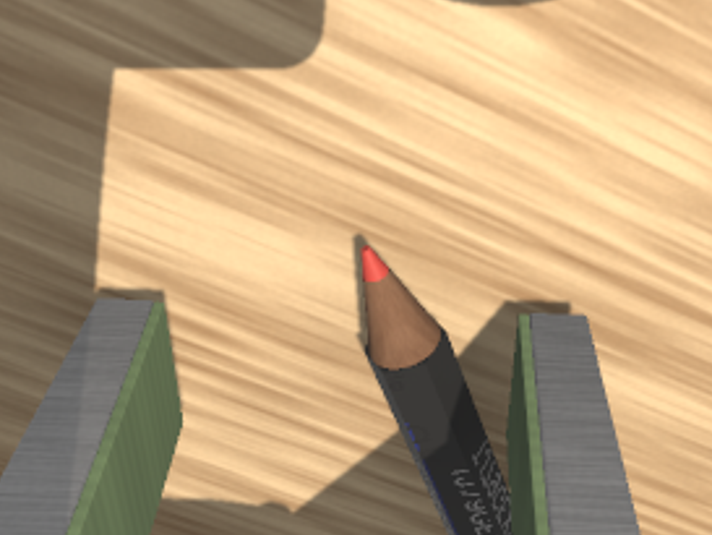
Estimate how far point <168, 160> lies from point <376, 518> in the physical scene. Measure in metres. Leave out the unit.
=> 0.066
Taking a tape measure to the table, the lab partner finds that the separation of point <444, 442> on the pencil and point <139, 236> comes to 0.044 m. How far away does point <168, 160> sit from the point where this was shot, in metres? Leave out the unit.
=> 0.111
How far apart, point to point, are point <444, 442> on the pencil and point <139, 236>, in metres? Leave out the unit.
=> 0.044
